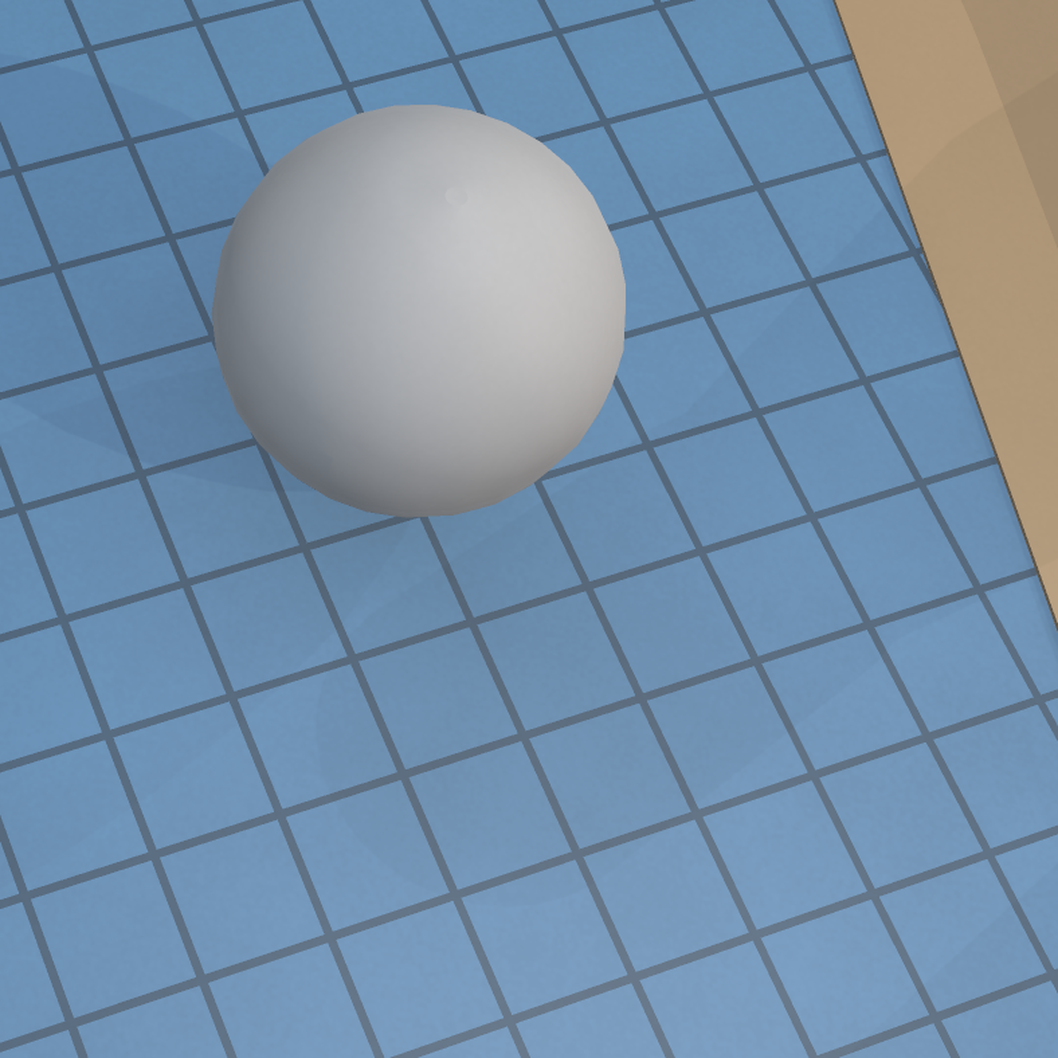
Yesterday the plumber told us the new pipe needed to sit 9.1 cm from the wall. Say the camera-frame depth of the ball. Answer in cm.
27.1
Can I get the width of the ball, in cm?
4.4
